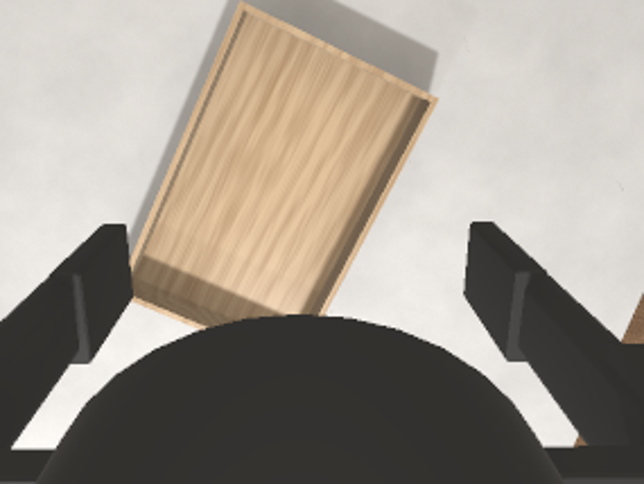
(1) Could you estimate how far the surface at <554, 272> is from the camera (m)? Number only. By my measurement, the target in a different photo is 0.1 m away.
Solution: 0.41
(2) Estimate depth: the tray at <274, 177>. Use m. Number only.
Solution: 0.36
